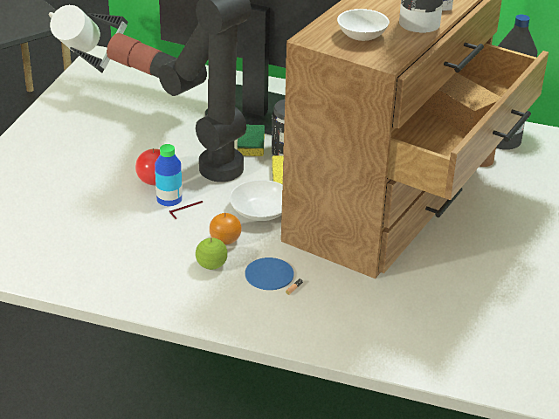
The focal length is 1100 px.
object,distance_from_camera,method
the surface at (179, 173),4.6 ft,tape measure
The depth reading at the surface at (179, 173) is 4.6 ft.
